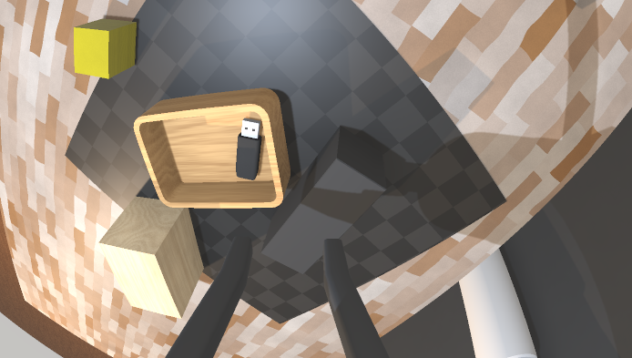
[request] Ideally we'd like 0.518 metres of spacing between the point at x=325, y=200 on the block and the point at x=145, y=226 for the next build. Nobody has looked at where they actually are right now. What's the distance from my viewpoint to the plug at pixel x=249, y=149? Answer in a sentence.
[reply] Measured from the camera, the plug at pixel x=249, y=149 is 0.235 metres away.
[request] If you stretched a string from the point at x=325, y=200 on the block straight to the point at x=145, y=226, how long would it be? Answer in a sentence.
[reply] Measured point to point, the point at x=325, y=200 on the block and the point at x=145, y=226 are 0.157 metres apart.
